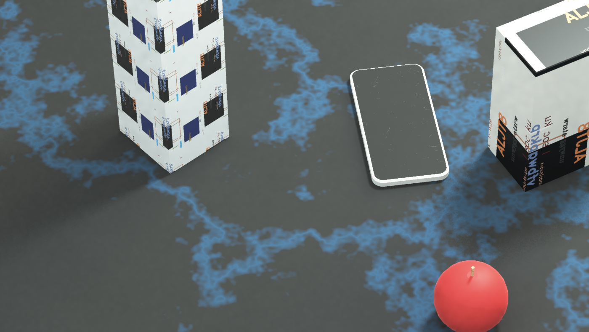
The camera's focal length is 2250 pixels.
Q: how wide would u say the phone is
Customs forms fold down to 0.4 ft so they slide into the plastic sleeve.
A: Maybe 0.2 ft.
